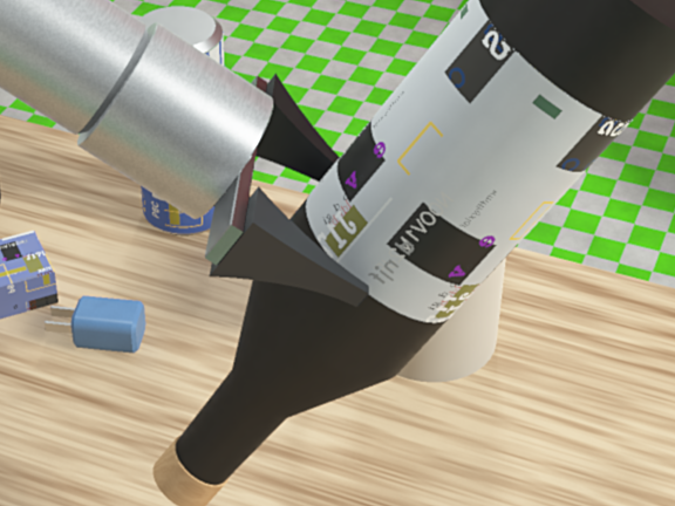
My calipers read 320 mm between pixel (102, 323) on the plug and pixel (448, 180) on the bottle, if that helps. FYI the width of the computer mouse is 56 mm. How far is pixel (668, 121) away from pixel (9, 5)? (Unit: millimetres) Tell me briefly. 2019 mm
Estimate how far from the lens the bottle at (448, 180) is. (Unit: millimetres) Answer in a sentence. It's 562 mm away.
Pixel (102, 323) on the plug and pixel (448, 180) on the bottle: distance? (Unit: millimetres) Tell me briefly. Straight line: 320 mm.
